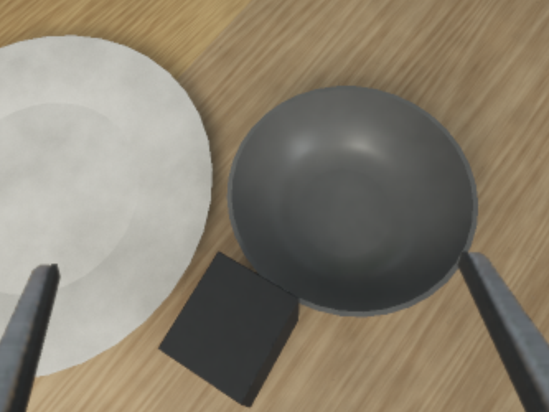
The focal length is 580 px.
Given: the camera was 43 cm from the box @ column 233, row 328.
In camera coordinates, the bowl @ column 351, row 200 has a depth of 56.5 cm.
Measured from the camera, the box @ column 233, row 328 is 43 cm away.
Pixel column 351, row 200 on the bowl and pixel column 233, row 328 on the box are 19.4 cm apart.
